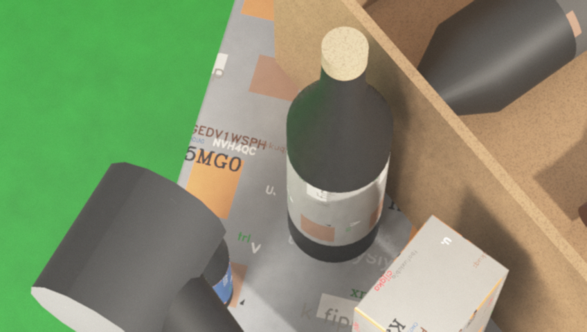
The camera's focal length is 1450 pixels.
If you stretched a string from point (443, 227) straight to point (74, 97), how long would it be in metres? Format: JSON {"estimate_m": 1.305}
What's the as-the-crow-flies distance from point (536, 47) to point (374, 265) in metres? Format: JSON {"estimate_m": 0.22}
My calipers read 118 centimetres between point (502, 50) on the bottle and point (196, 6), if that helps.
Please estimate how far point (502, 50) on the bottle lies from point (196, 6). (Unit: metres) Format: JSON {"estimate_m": 1.18}
